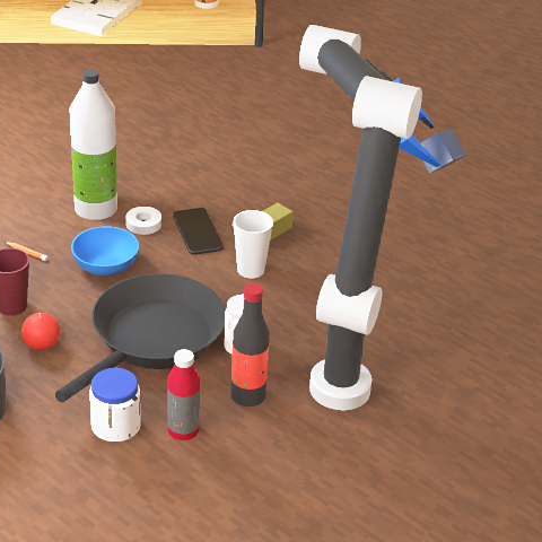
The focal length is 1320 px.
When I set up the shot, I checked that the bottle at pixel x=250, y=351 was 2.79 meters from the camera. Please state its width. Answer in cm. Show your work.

Depth = 279.0 cm (given)
Endpoints: (232, 344), (267, 345)
Size in pixels = √((267 - 232)² + (345 - 344)²) = 35 px
Physical size = depth · size in pixels / focal length = 279.0 · 35 / 1320 = 7.4 cm
